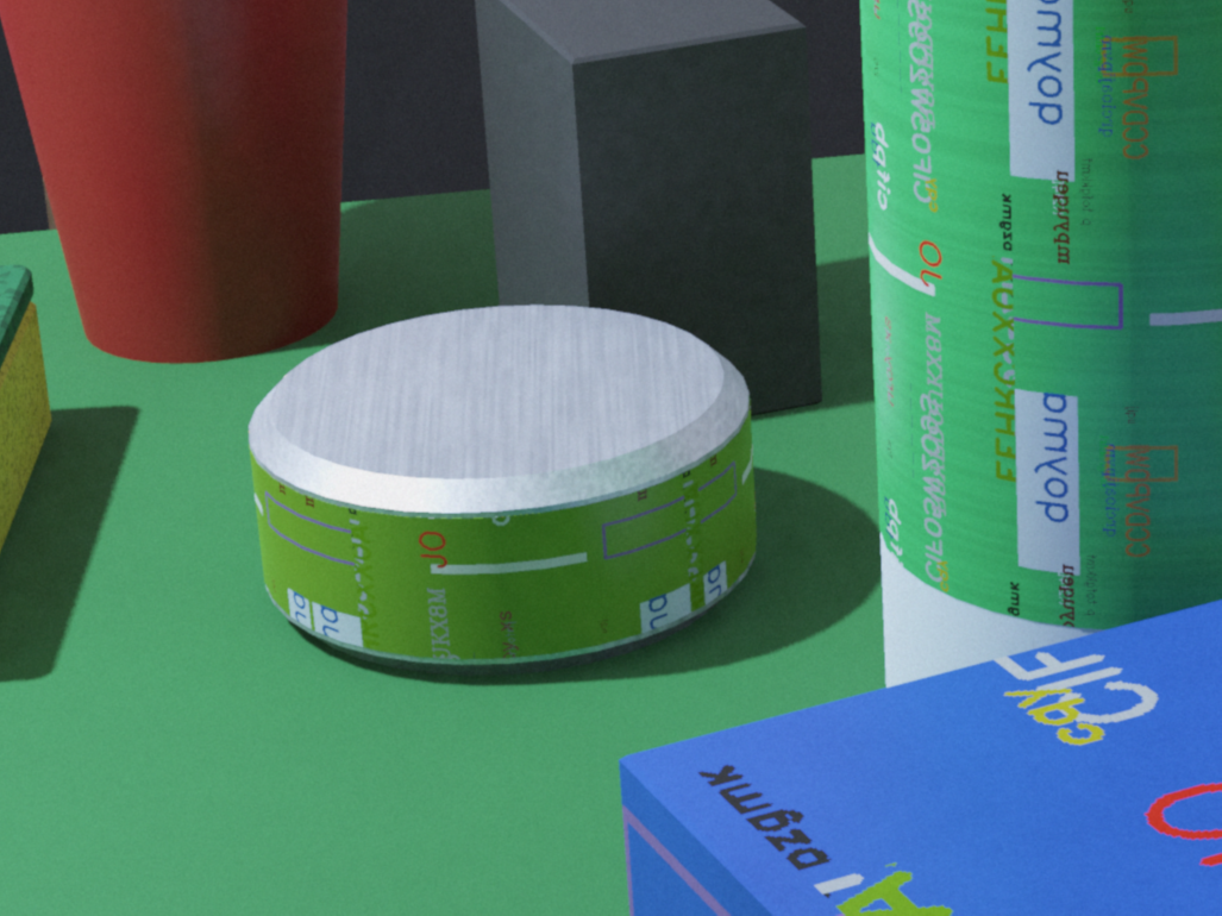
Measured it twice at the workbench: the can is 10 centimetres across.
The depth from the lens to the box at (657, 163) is 77 centimetres.
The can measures 10 centimetres across.
